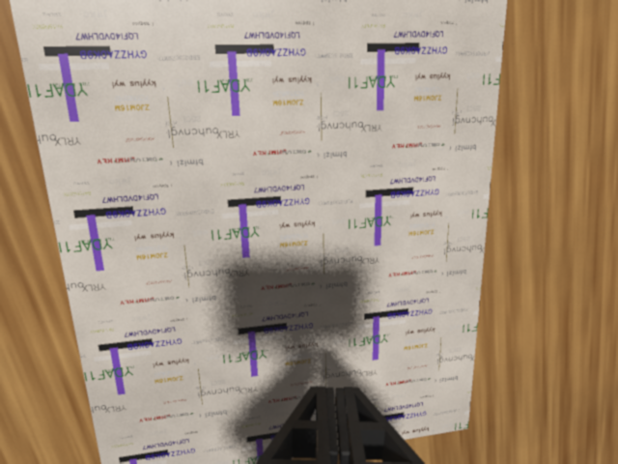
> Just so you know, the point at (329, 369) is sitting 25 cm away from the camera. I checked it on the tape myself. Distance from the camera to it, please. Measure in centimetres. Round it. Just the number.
25
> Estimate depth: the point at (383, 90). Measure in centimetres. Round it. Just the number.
21
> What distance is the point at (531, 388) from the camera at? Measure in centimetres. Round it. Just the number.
28
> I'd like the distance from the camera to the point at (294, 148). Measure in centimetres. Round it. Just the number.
21
